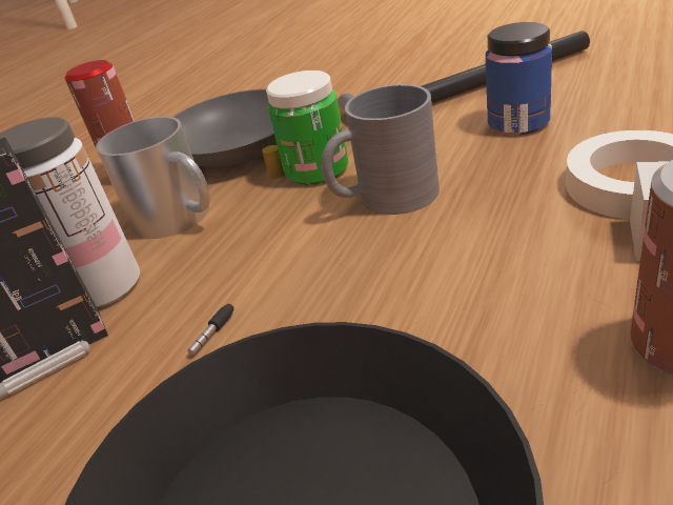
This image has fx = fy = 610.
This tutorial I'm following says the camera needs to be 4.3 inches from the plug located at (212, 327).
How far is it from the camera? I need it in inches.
18.5

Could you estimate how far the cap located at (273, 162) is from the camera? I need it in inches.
25.9

